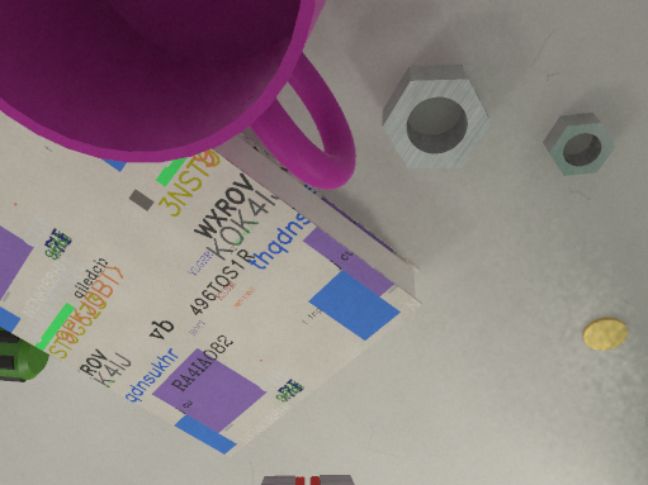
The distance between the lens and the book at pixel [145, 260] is 230 millimeters.
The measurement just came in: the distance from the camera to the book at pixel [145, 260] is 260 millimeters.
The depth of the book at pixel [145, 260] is 260 millimeters.
